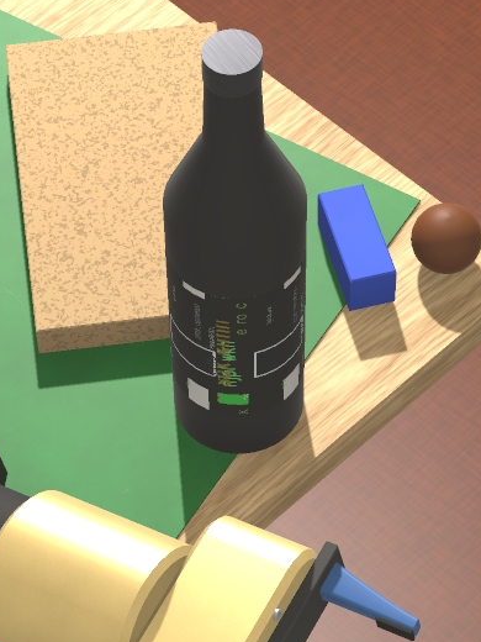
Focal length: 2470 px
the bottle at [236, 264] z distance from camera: 1279 millimetres.
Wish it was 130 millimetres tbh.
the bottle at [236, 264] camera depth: 1279 millimetres.
